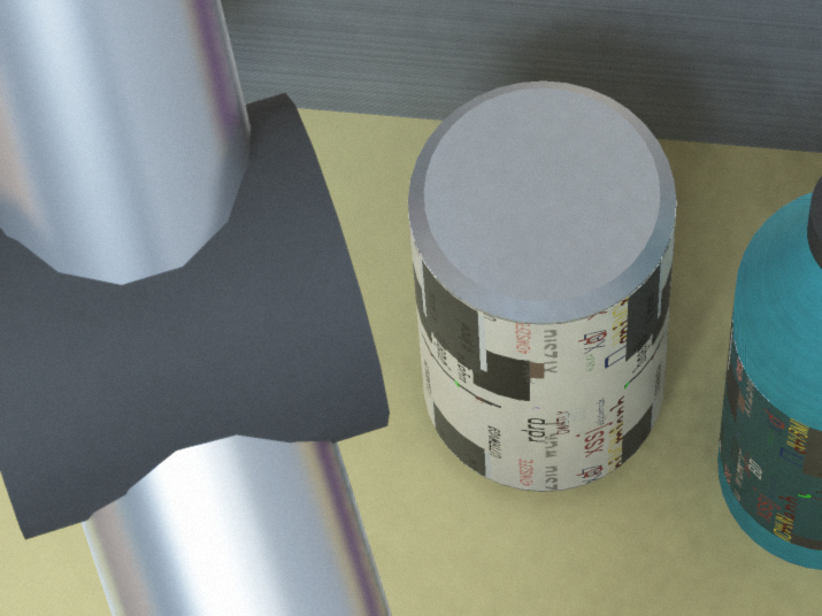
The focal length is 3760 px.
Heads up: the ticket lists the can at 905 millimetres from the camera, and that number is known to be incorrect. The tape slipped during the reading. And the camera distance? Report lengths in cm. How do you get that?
True size ≈ 6.4 cm
Endpoints: (415, 286), (670, 286)
Apparent size = 670 - 415 = 255 px
Depth = focal length * true size / apparent size = 3760 * 6.4 / 255 = 94.4 cm
